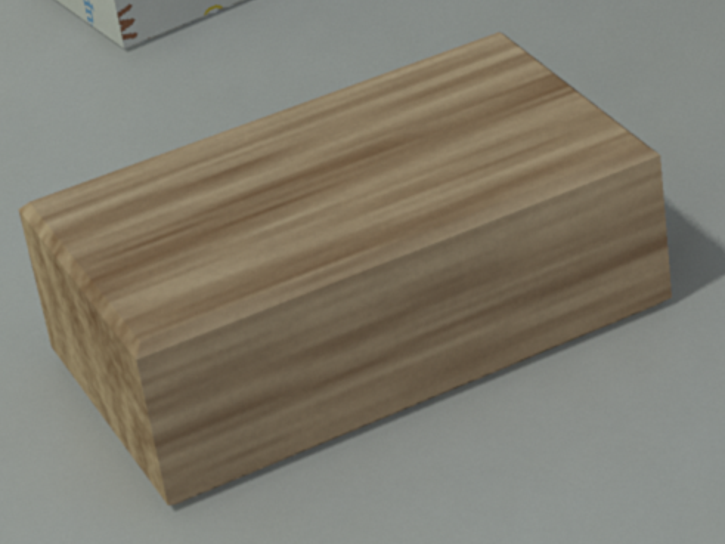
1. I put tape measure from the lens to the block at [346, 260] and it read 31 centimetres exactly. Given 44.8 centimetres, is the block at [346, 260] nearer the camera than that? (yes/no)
yes
